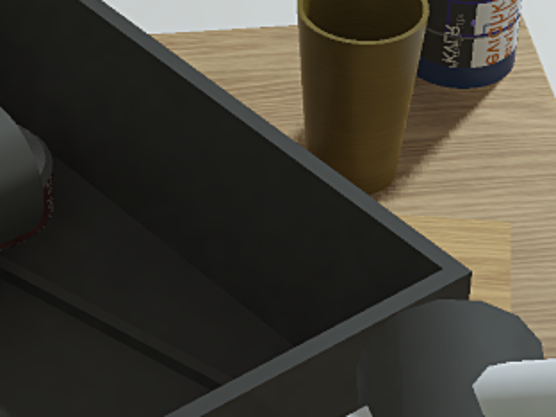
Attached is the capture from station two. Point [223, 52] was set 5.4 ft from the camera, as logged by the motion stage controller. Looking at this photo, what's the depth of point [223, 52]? 5.4 ft
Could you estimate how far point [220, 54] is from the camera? around 5.4 ft
